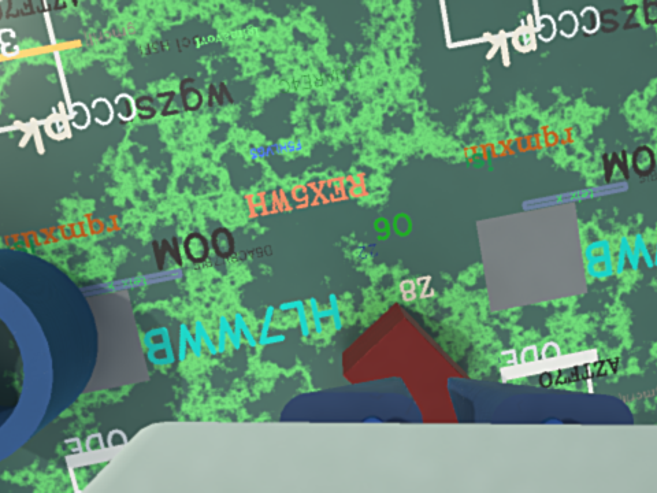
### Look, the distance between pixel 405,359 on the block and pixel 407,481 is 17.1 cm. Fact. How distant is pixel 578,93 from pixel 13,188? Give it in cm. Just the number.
27.4

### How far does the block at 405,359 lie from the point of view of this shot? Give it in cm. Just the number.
23.4

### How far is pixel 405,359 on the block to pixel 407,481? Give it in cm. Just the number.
17.1

